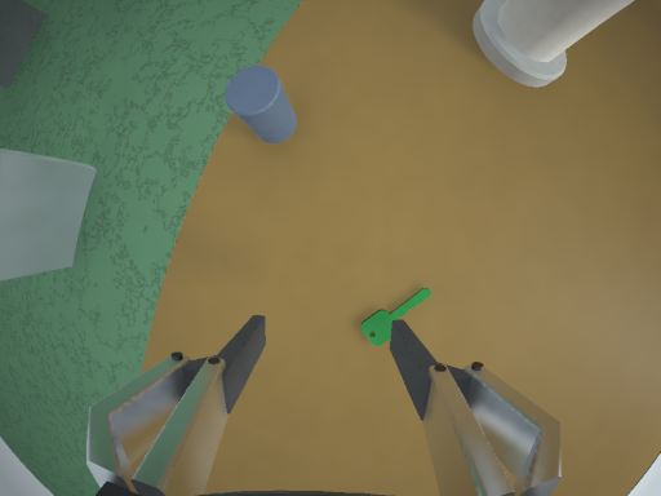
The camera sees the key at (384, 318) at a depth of 0.197 metres.
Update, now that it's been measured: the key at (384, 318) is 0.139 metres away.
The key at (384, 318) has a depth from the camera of 0.139 metres.
